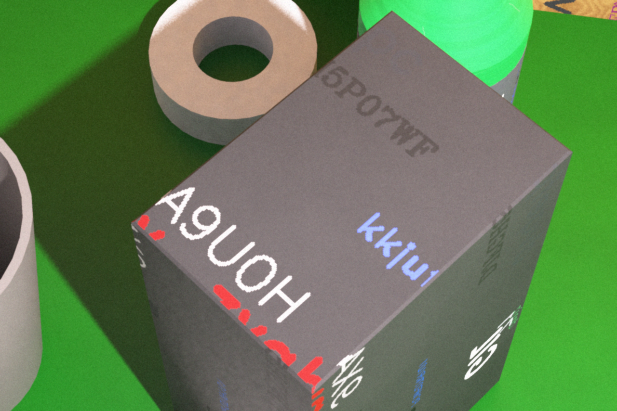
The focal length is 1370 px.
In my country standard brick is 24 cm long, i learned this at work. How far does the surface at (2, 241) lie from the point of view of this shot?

47.6 cm.

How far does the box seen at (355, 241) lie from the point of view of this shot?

34.3 cm.

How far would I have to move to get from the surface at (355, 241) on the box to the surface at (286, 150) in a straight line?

3.2 cm.

